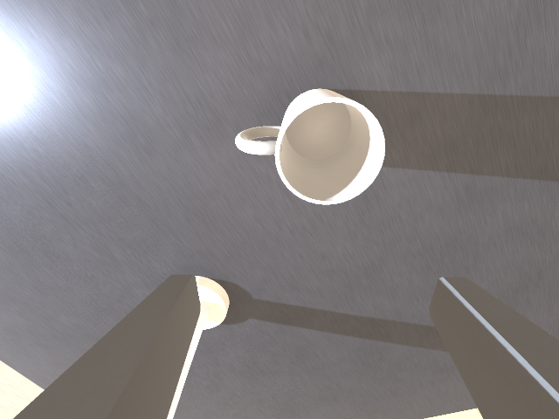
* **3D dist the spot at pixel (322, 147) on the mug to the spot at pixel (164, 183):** 0.19 metres
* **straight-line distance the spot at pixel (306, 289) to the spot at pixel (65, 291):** 0.37 metres
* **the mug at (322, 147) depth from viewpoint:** 0.282 metres
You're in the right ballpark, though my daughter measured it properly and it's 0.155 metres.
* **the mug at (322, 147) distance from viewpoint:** 0.155 metres
